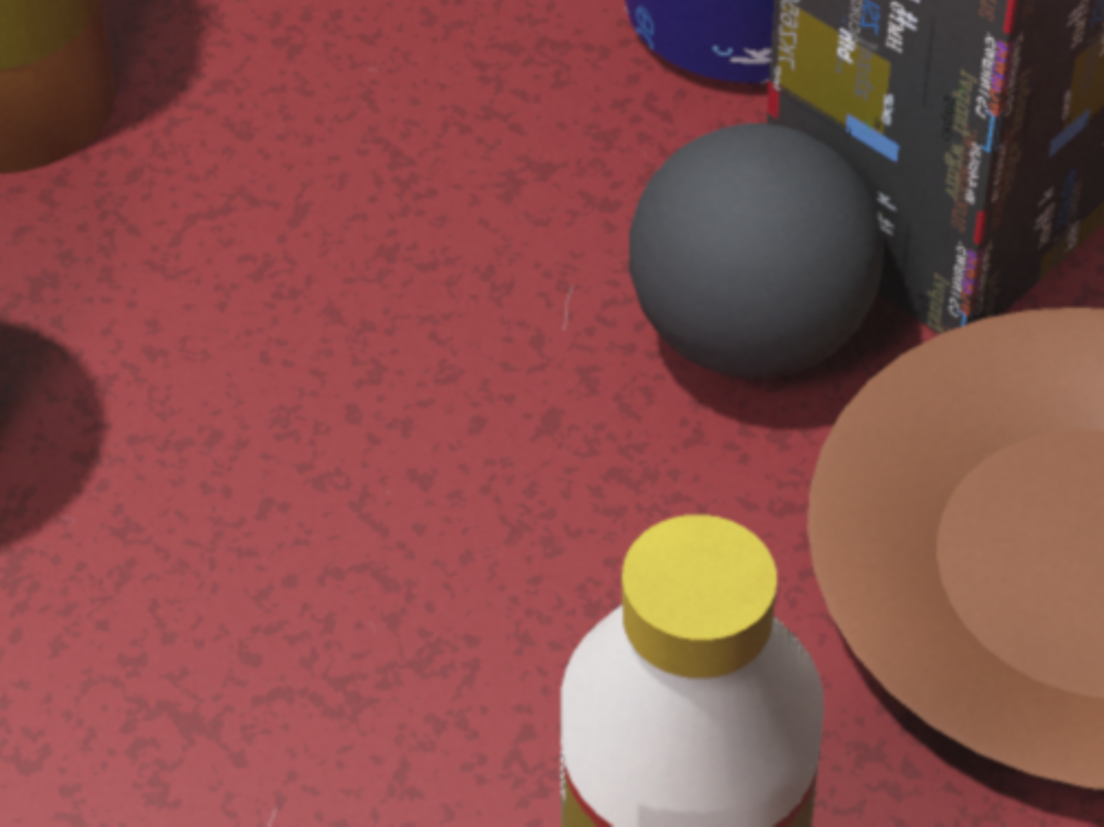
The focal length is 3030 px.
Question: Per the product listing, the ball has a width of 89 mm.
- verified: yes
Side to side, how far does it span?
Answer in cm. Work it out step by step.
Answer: Real span = 8.9 cm (as stated)
There's nothing to calculate: the width is 8.9 cm.
